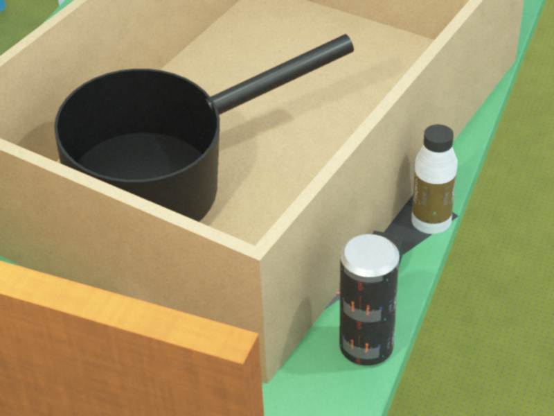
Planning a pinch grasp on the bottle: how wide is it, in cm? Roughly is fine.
4
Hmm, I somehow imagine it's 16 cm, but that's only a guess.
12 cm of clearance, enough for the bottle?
Yes.
